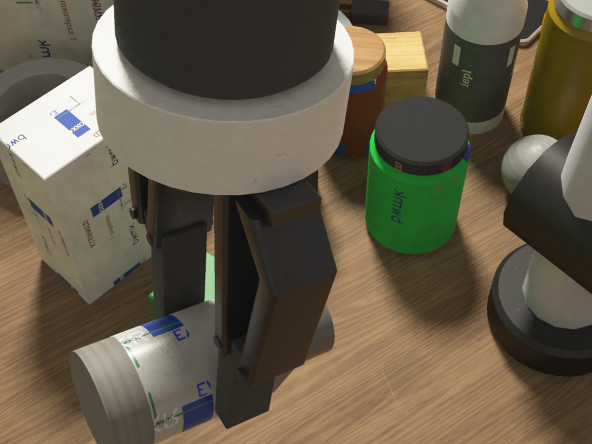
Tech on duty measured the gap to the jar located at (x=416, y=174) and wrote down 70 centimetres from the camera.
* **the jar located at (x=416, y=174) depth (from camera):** 70 centimetres.
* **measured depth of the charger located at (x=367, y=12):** 94.1 centimetres.
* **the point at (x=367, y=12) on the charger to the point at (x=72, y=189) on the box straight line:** 40.8 centimetres.
